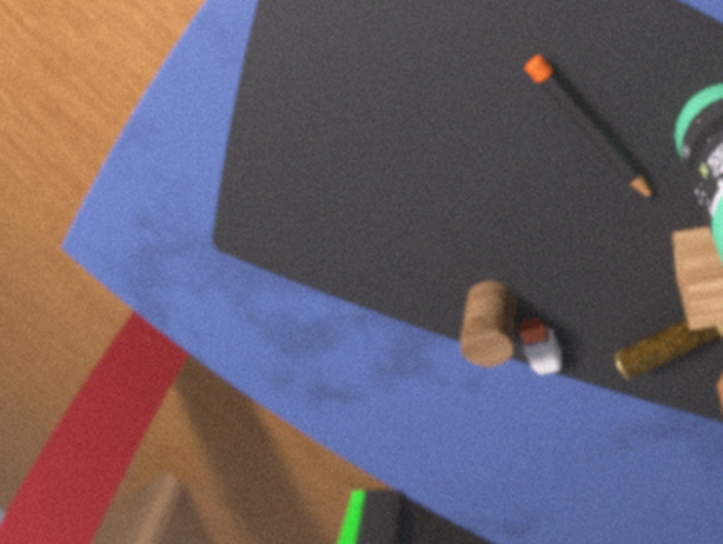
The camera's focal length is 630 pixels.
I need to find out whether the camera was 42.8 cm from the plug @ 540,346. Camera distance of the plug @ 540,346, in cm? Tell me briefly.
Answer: 35.5 cm or so.
